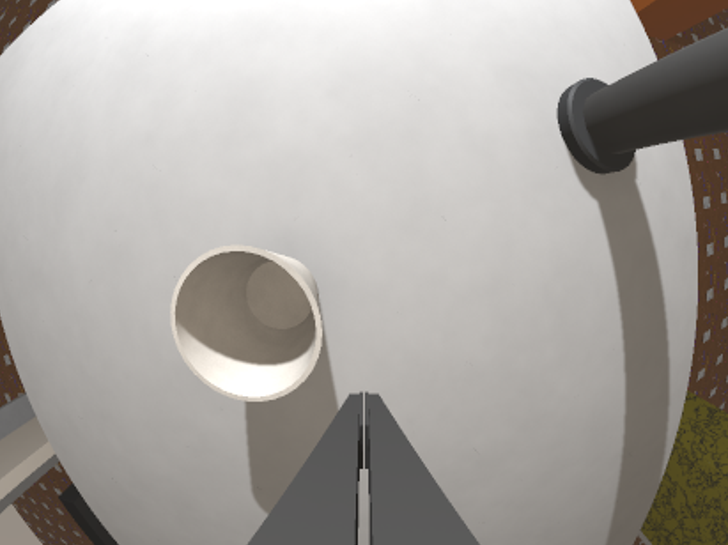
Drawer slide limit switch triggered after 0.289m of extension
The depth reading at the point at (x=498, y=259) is 0.249m.
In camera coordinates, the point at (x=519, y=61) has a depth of 0.227m.
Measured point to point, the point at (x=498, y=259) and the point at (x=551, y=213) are 0.065m apart.
